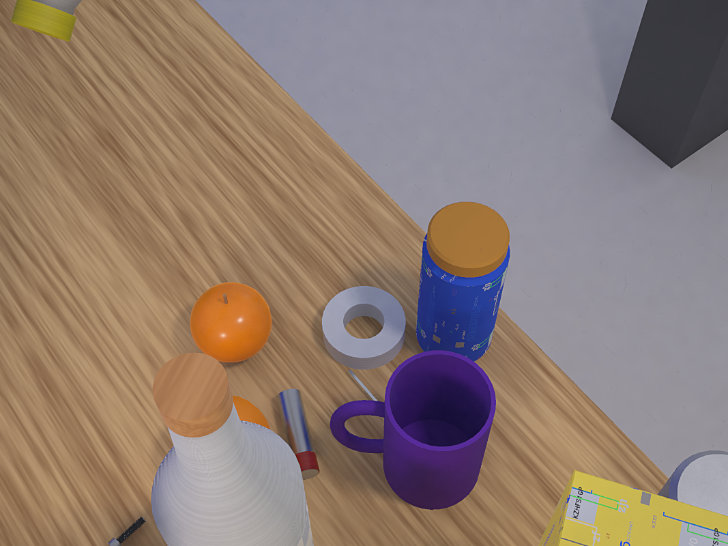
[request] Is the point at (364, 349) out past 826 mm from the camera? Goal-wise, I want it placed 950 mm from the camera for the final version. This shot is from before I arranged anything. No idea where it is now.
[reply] No.
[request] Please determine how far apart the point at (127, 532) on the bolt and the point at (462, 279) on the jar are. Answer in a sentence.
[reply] It comes to 287 mm.
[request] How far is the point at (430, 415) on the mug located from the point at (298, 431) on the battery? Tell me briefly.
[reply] Roughly 98 mm in a straight line.
